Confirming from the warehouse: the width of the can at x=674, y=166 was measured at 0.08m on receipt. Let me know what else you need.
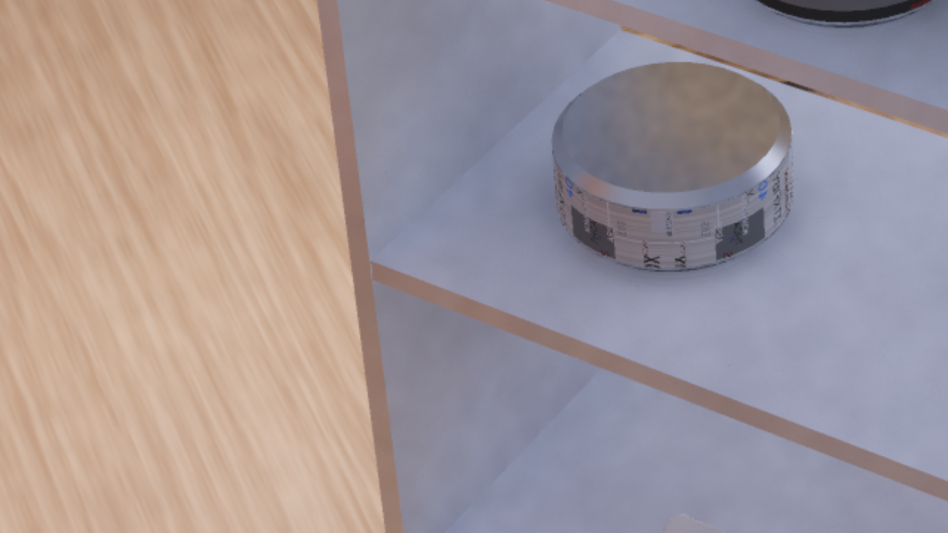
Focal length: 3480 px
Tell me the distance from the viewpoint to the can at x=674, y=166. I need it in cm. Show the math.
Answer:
Physical size ~ 8.0 cm (as stated)
Edges: (554, 171), (791, 162)
Size in pixels = sqrt((791 - 554)**2 + (171 - 162)**2) = 237 px
Depth = focal length * physical size / size in pixels = 3480 * 8.0 / 237 = 117.5 cm
